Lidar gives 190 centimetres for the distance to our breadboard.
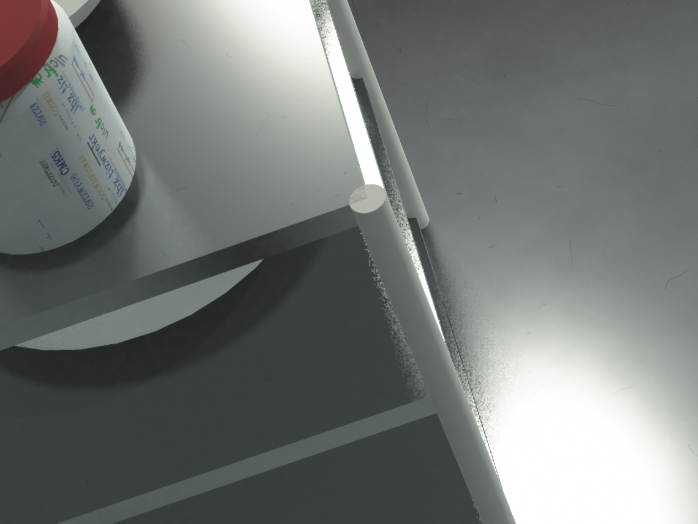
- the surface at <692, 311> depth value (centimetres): 126.9
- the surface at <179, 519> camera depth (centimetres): 108.9
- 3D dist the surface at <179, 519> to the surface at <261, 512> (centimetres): 4.6
